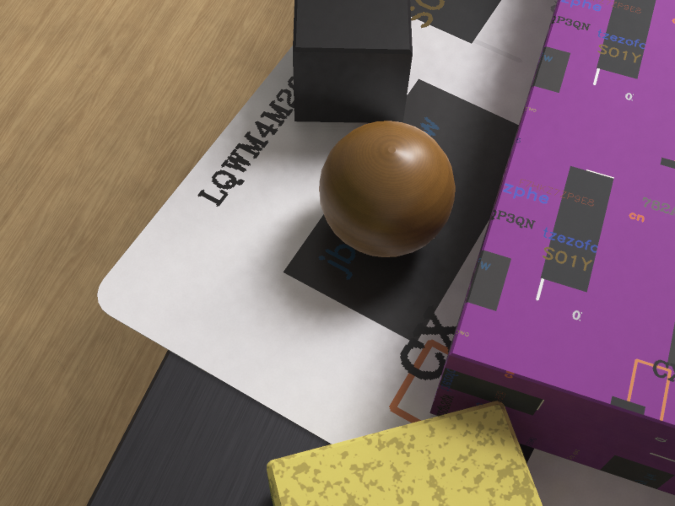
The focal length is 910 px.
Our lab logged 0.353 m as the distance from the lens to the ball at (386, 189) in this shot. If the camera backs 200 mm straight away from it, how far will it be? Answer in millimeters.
553
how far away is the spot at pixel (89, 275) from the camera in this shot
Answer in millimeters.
1118
